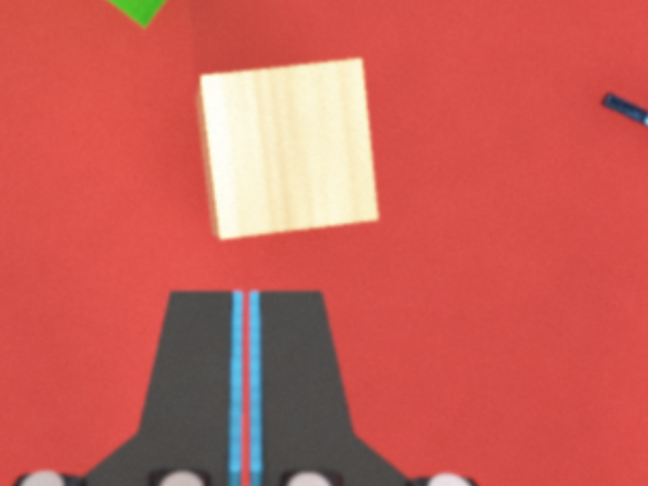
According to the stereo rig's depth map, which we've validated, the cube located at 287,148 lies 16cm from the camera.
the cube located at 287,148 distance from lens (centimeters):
16
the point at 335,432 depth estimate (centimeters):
8.6
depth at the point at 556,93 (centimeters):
20.3
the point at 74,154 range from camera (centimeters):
18.2
